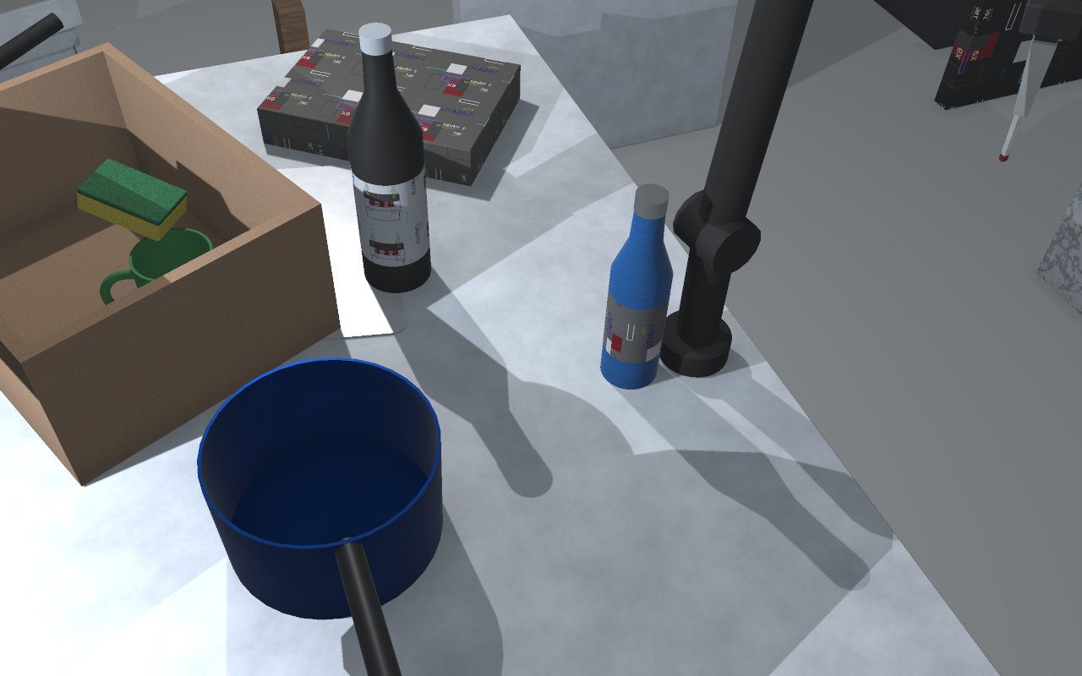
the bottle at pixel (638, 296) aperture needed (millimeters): 58
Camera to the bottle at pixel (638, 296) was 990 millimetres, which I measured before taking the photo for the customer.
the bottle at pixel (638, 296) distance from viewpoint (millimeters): 990
